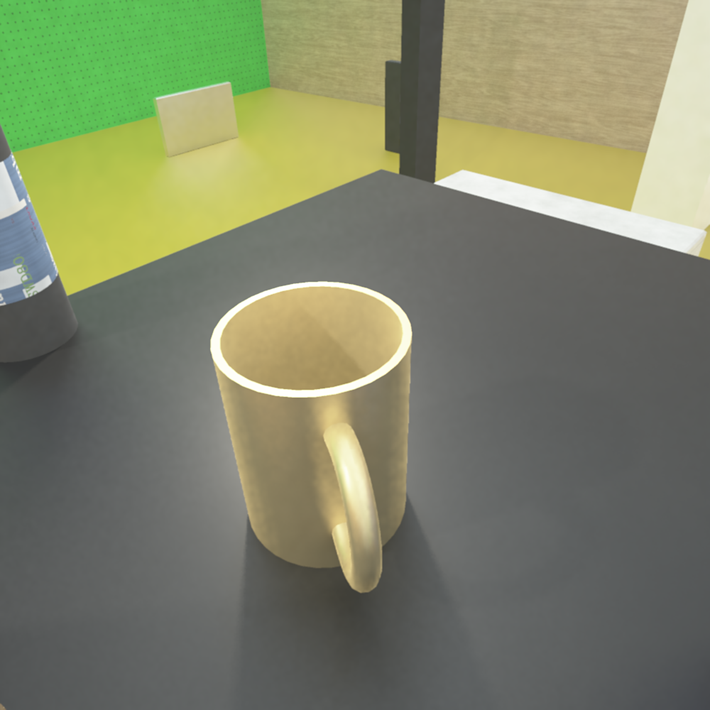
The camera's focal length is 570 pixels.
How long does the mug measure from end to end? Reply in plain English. I'd say 11.5 cm.
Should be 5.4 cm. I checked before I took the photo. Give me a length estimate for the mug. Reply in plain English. No need to estimate: it's 5.4 cm.
